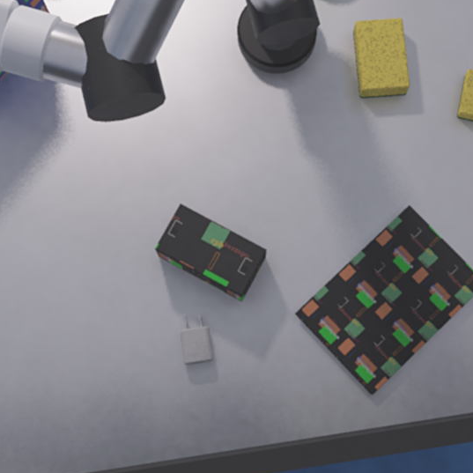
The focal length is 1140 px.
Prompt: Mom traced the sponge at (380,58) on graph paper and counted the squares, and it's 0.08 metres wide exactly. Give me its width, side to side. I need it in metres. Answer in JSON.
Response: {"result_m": 0.08}

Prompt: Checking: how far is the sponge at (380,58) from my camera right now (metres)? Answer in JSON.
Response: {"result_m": 1.78}

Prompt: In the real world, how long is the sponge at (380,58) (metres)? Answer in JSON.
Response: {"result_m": 0.12}

